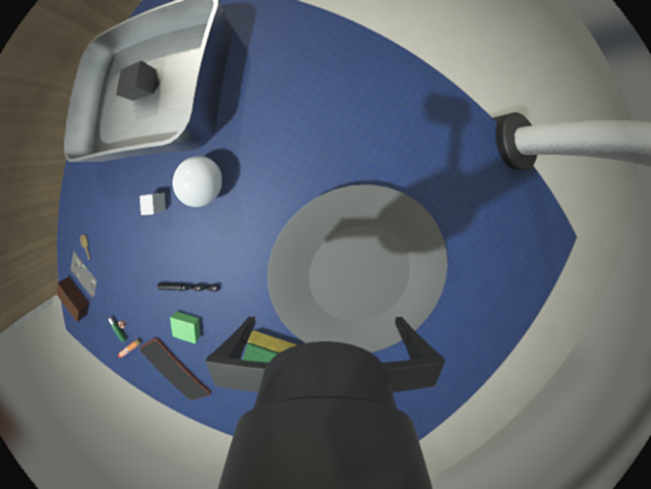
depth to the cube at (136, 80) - 0.17m
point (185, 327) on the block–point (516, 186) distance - 0.55m
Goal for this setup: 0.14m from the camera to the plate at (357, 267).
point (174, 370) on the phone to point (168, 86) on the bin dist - 0.46m
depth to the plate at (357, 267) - 0.29m
